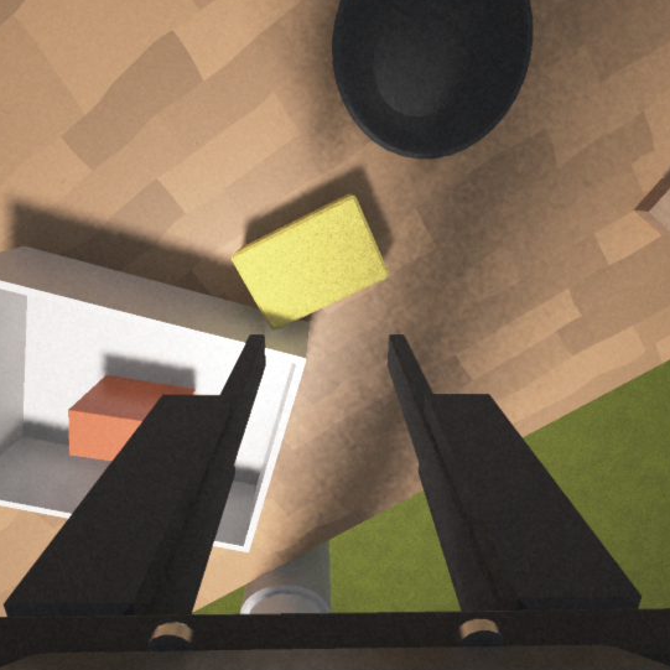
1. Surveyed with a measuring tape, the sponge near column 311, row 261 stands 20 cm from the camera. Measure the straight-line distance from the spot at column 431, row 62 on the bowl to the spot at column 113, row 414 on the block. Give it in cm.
About 23.8 cm
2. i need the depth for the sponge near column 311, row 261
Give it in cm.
20 cm
